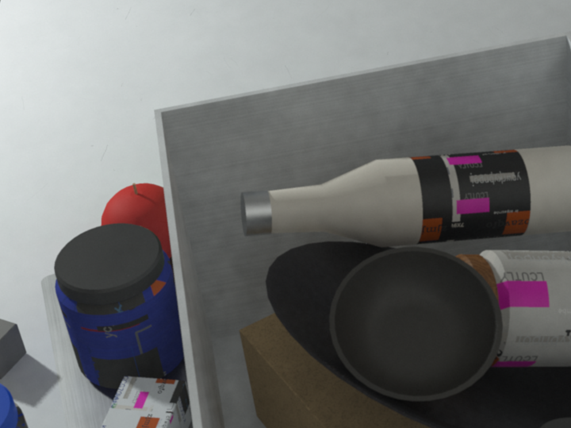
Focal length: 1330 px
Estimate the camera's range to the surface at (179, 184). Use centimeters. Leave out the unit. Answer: 96.4
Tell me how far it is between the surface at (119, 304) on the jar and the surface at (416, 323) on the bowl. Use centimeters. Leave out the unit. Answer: 26.6
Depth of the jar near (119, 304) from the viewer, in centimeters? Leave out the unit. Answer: 97.6
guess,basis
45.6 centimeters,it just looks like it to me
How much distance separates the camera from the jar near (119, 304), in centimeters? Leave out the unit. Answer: 97.6
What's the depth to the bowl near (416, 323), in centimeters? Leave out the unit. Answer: 80.1
